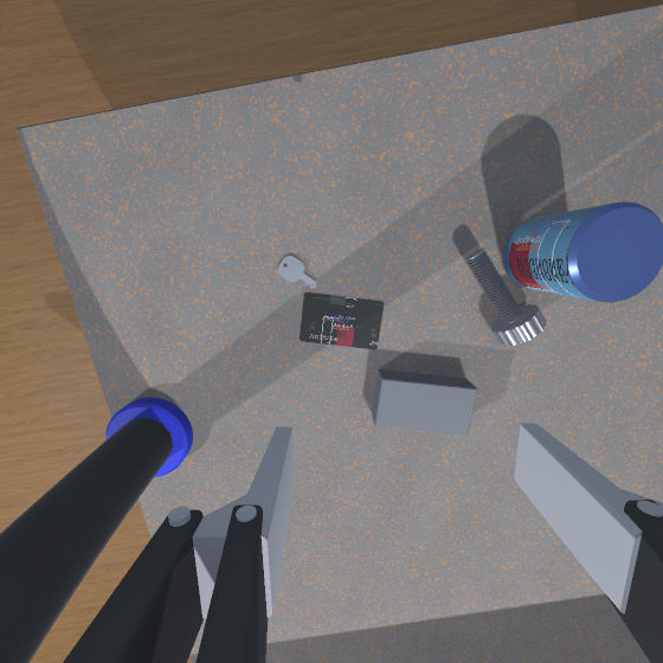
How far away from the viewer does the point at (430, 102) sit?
33.9 centimetres
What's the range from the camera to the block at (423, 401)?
36.9 centimetres
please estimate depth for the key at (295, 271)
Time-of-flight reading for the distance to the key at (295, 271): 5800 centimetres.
I think there's been a mix-up: it looks like 36.9 centimetres, not 5800 centimetres.
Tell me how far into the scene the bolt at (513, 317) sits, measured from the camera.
35.2 centimetres
